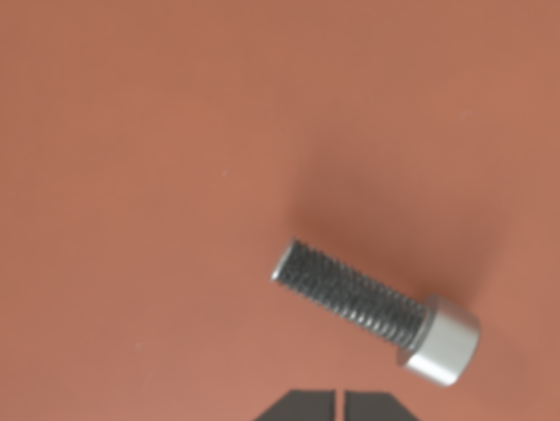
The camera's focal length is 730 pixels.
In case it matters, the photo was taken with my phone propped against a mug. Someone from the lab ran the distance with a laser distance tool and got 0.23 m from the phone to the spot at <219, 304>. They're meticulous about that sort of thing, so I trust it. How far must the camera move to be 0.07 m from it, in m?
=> 0.16 m
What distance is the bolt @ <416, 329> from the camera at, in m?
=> Approx. 0.205 m
